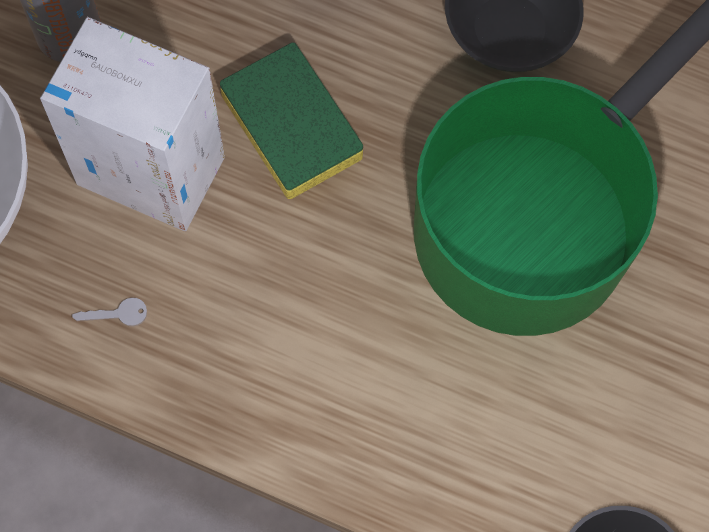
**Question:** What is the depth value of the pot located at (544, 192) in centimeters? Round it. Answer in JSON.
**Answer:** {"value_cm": 115}

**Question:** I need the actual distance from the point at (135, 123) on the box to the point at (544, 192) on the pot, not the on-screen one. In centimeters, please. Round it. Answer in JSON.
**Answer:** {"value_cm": 33}

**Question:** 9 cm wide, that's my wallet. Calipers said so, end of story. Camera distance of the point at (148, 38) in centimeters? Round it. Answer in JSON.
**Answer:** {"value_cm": 119}

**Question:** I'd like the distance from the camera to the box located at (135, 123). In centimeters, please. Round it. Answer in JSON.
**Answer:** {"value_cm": 100}

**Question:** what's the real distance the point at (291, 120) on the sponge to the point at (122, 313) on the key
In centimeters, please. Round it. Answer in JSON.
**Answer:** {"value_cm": 19}

